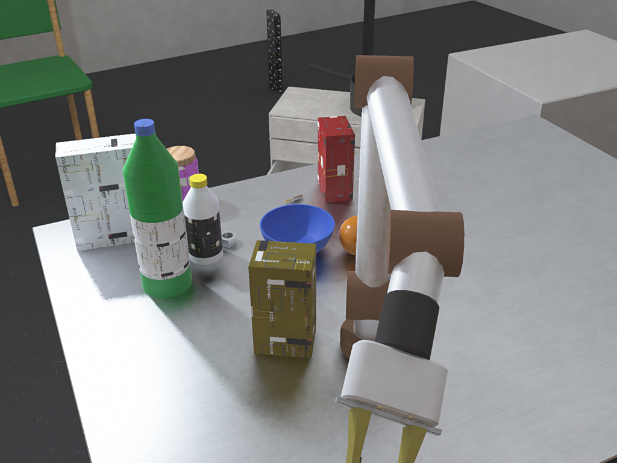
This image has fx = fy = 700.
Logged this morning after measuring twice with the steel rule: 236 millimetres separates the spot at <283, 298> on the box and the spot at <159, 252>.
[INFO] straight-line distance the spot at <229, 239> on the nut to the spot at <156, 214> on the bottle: 216 millimetres
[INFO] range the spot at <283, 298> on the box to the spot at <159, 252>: 236 millimetres
